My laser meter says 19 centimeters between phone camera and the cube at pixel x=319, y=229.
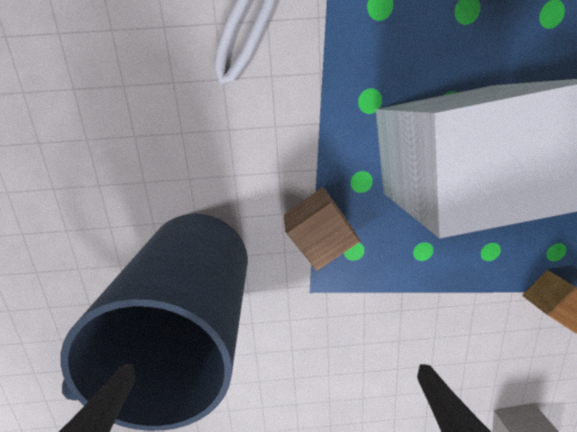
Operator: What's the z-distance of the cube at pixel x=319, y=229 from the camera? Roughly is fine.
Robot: 19 centimeters
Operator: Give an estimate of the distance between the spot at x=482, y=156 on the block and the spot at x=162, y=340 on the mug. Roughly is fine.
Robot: about 19 centimeters
